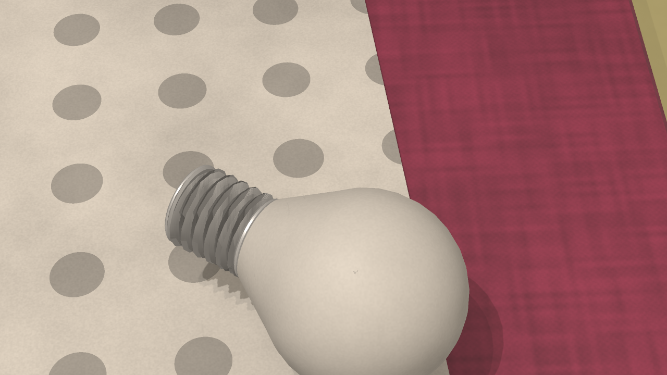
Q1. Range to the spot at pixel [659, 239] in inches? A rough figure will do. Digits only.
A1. 15

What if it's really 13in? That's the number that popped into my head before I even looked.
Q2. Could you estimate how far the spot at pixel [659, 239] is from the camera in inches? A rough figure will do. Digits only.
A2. 15

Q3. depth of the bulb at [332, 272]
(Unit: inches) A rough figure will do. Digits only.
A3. 12

